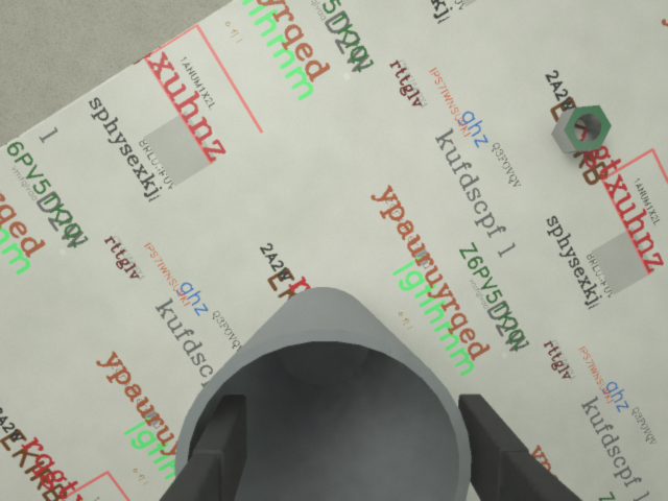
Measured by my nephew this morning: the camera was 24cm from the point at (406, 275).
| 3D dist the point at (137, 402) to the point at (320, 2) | 26cm |
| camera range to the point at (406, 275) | 24cm |
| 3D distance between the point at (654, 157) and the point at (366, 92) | 18cm |
